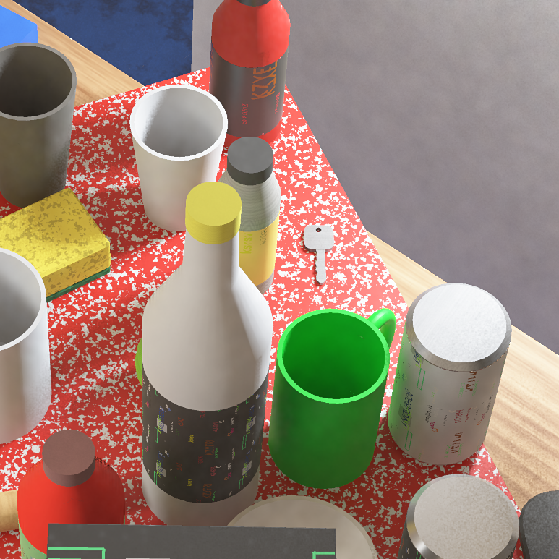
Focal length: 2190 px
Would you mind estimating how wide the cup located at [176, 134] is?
About 0.06m
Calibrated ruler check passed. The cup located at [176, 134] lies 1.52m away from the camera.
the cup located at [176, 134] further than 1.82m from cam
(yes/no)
No
